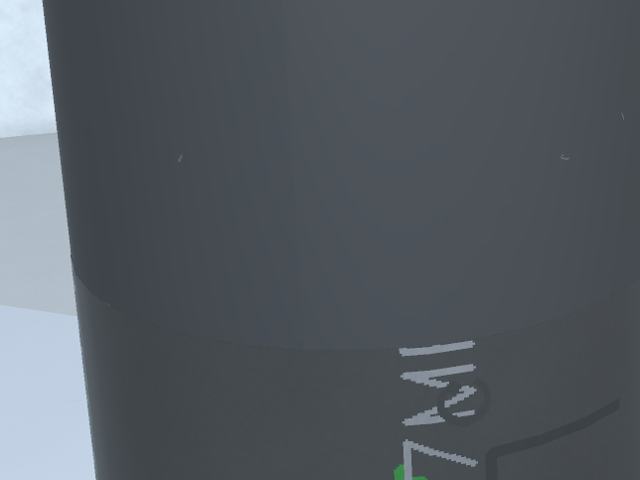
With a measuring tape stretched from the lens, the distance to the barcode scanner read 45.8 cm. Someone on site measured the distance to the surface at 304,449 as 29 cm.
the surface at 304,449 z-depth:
29 cm
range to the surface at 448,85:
26.8 cm
